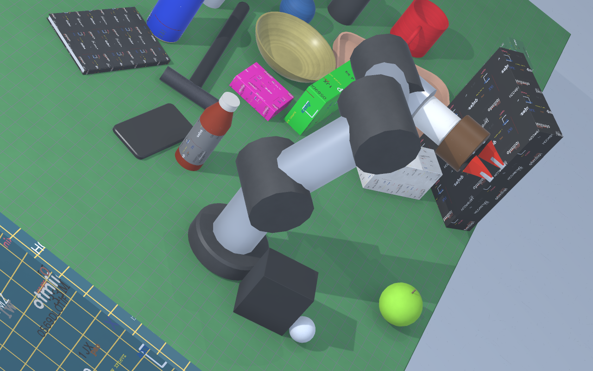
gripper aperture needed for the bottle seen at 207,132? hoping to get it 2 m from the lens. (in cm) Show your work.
Distance from the camera ≈ 196.4 cm
Edge pixels: (196, 122), (221, 139)
Size in pixels = √((221 - 196)² + (139 - 122)²) = 30 px
Focal length ≈ 1260 px
True size = distance from the camera × size in pixels / focal length = 196.4 × 30 / 1260 = 4.7 cm
